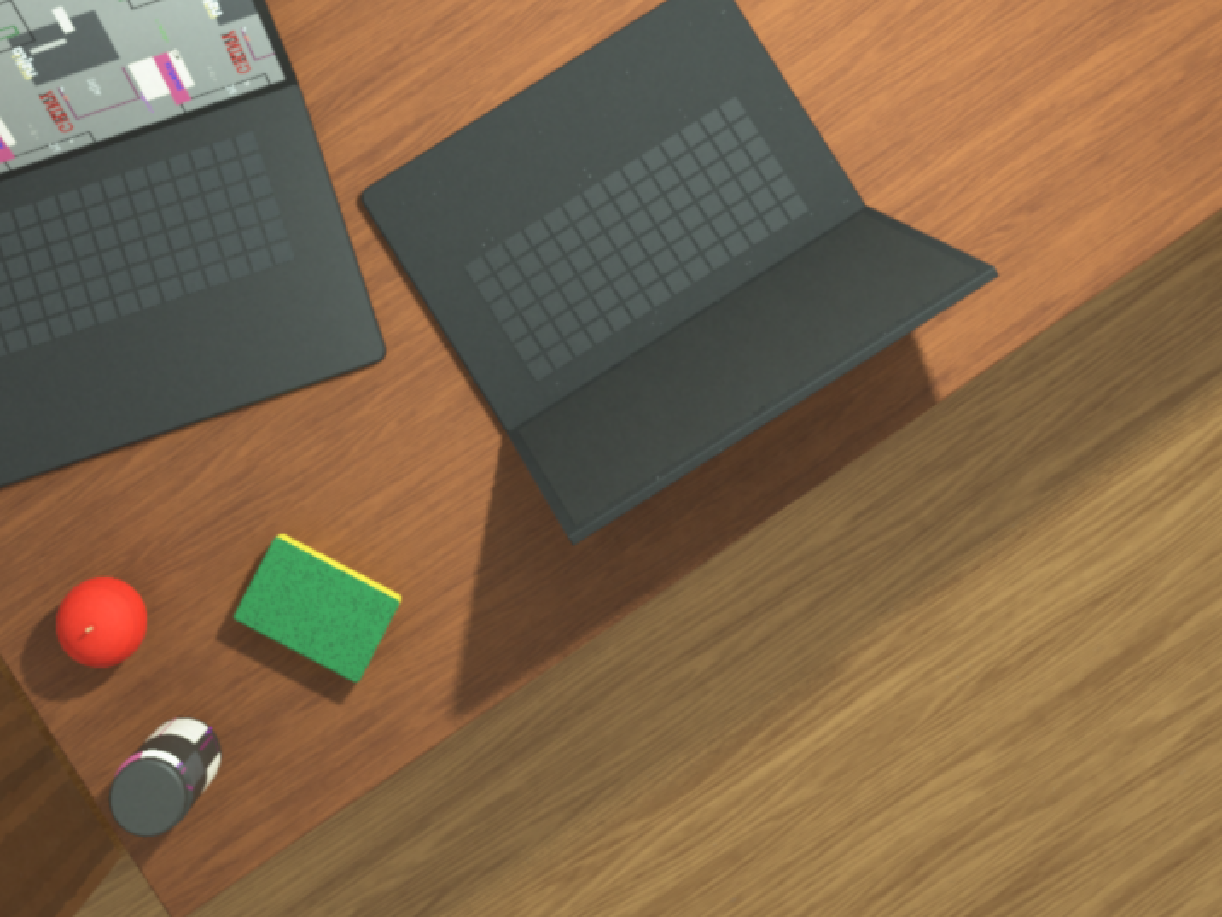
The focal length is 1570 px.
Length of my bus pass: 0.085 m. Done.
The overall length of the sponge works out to 0.113 m.
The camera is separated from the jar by 1.133 m.
